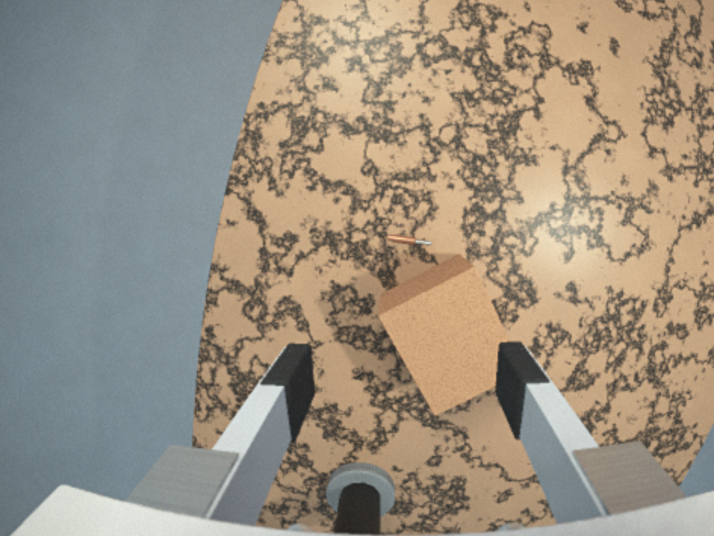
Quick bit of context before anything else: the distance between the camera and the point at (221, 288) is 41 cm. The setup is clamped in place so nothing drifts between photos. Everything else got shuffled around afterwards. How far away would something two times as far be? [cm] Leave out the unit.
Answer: 82
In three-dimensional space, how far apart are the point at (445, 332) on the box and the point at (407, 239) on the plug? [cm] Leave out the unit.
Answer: 10
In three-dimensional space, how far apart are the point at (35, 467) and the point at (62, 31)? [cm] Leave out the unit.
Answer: 181.9
